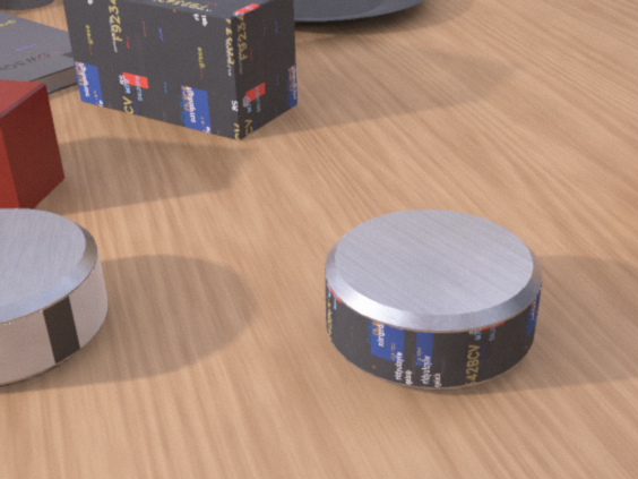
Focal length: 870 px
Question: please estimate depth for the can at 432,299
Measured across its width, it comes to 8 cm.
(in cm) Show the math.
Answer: True size ≈ 8.0 cm (as stated)
Edges: (326, 300), (539, 300)
Size in pixels = 539 − 326 = 213 px
Depth = focal length × true size / size in pixels = 870 × 8.0 / 213 = 32.7 cm
